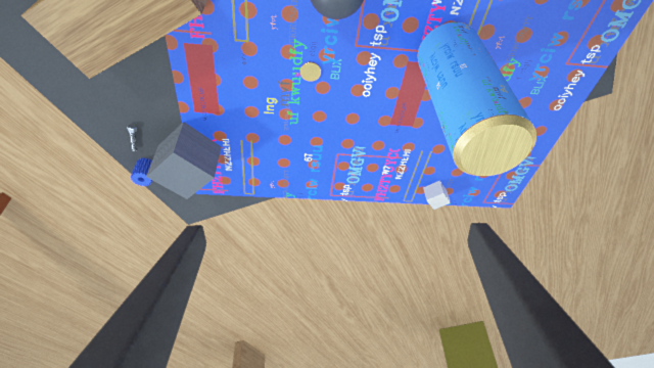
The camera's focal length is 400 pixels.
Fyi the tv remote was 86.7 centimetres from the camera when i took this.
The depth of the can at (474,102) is 25.9 centimetres.
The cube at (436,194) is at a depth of 46.5 centimetres.
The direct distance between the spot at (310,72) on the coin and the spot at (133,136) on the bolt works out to 19.3 centimetres.
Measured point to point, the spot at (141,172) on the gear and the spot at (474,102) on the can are 33.4 centimetres apart.
